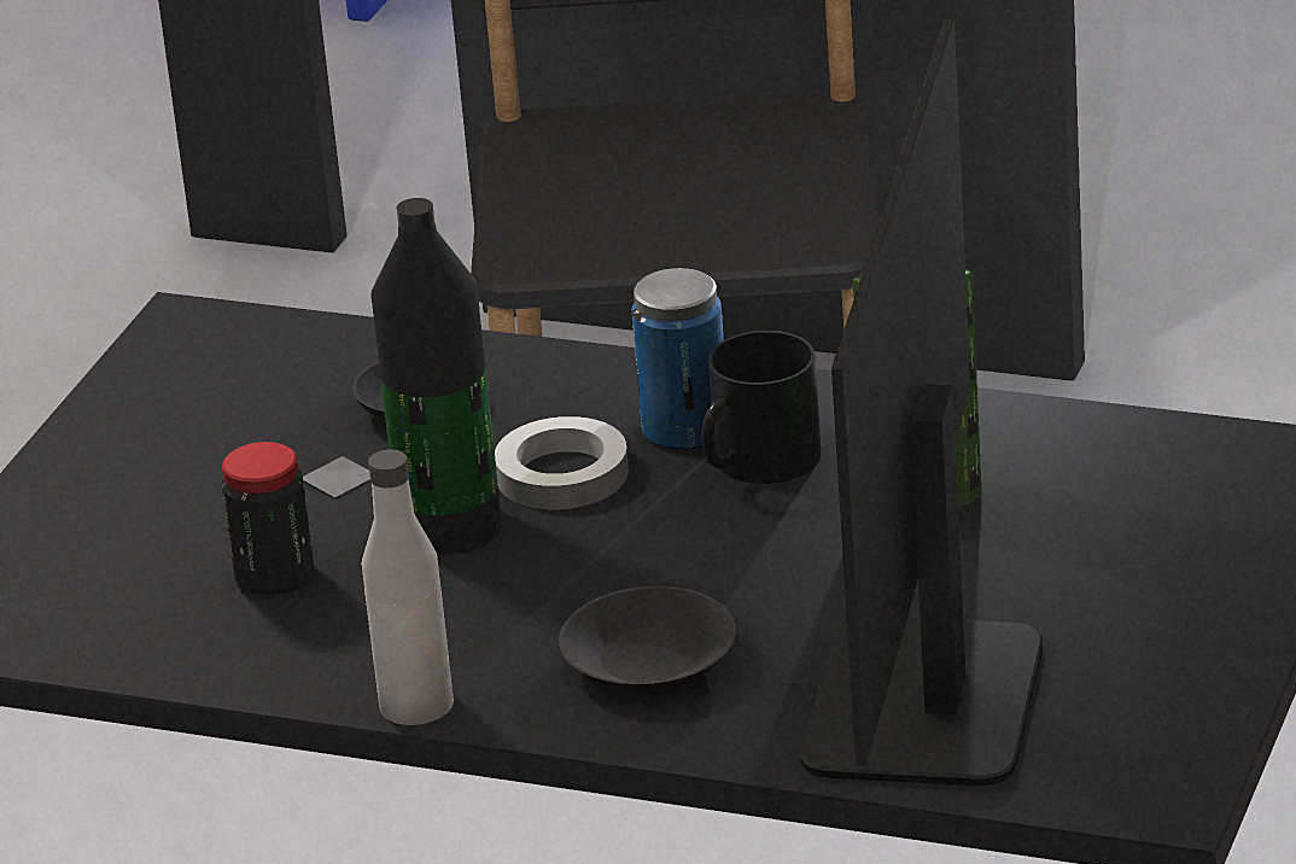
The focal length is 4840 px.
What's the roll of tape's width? It's about 0.11 m across.
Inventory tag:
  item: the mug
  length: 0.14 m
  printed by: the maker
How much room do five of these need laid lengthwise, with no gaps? Going by the figure you gave, it's 0.7 m.
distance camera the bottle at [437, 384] The depth is 4.13 m.
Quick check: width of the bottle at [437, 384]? 0.09 m wide.
